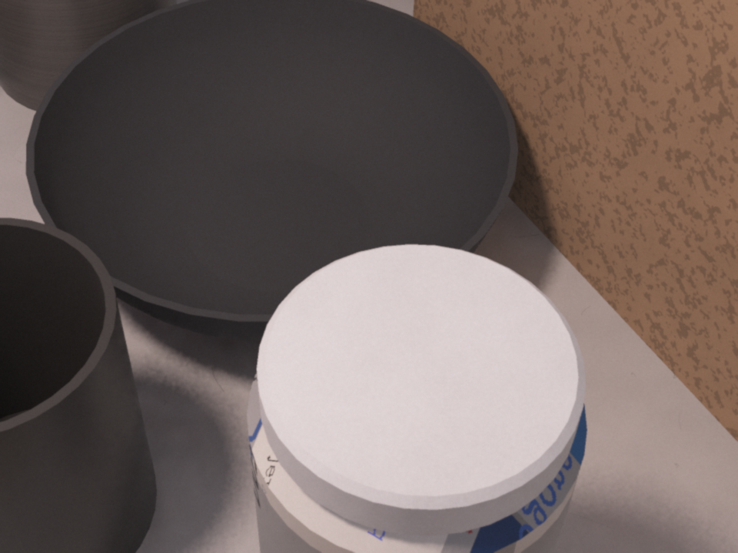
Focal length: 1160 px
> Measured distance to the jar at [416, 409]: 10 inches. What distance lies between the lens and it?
10 inches
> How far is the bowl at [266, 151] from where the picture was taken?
20.4 inches
